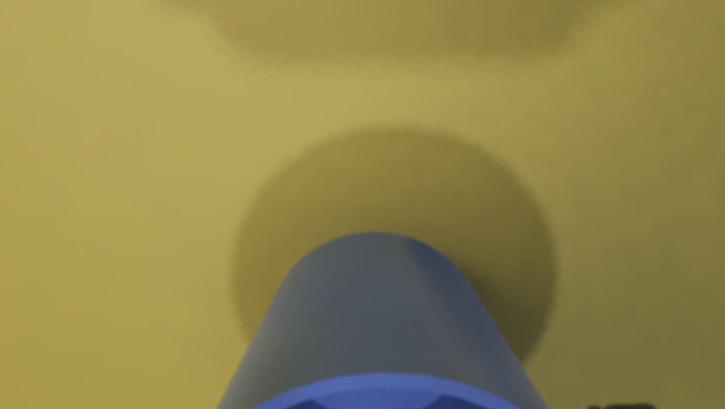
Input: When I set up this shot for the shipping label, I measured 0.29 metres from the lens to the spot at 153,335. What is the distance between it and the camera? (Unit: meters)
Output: 0.29 metres.
